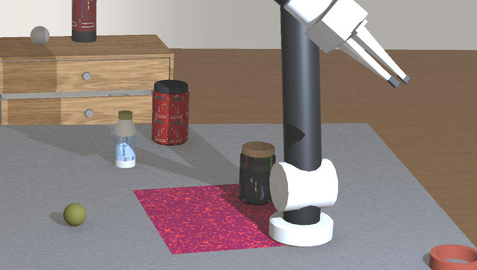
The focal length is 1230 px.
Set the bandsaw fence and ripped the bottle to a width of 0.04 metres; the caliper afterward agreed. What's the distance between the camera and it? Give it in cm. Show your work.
Real size = 4.0 cm (as stated)
Opposite edges: (115, 139), (135, 139)
Apparent size = 135 − 115 = 20 px
Distance from the camera = focal length × real size / apparent size = 1230 × 4.0 / 20 = 246.0 cm
